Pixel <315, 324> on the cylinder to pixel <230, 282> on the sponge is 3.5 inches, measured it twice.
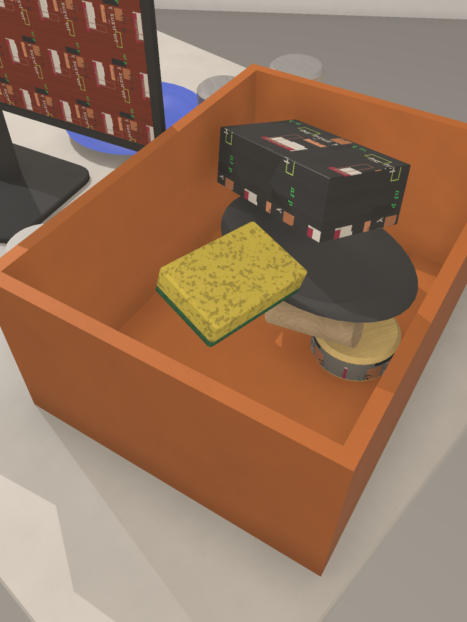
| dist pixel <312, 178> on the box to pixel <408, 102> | 63.8 inches. |
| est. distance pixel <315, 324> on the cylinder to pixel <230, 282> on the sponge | 3.5 inches. |
